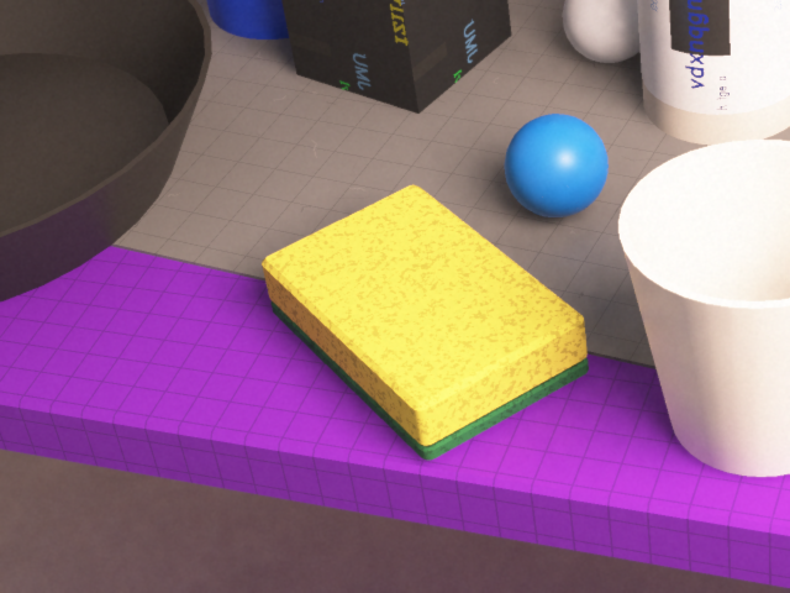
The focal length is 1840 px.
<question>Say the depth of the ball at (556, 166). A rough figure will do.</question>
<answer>0.69 m</answer>
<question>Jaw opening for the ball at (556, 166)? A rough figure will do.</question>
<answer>0.04 m</answer>
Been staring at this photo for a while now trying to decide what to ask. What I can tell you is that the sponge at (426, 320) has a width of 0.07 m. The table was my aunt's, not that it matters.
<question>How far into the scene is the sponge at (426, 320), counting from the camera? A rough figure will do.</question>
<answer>0.61 m</answer>
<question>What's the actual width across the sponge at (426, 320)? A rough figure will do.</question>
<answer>0.07 m</answer>
